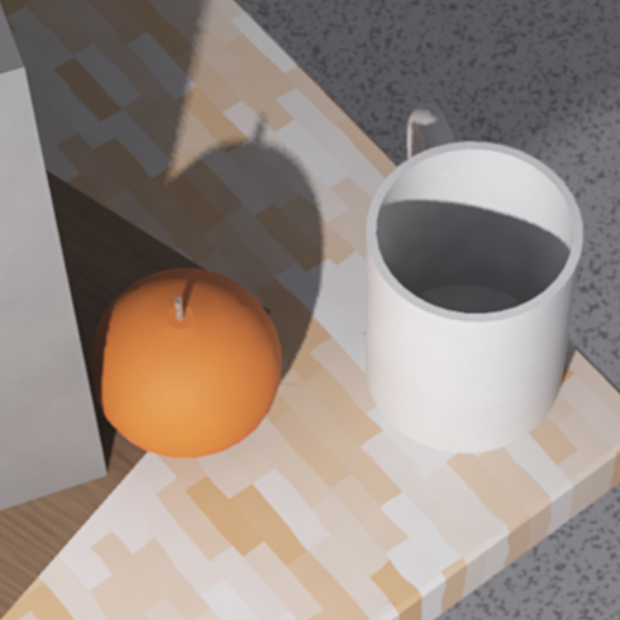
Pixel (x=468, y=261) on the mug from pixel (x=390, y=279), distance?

86 mm

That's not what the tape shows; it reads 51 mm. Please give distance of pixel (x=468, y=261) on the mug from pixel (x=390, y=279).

51 mm

